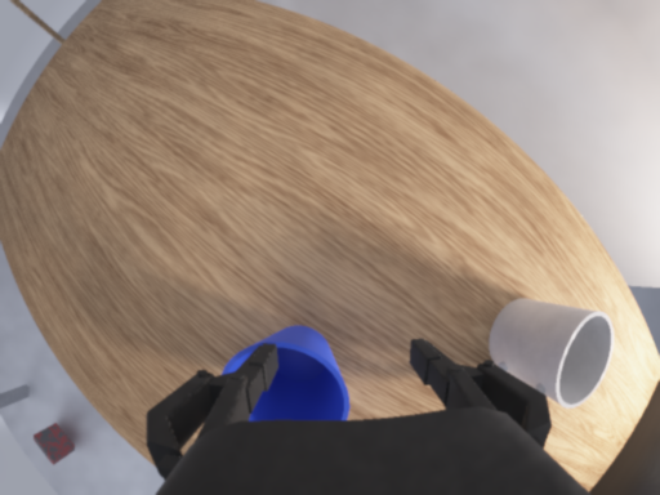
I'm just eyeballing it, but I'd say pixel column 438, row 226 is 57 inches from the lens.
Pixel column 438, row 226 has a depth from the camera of 8.7 inches.
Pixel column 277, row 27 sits 9.3 inches from the camera.
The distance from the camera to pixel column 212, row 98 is 9.1 inches.
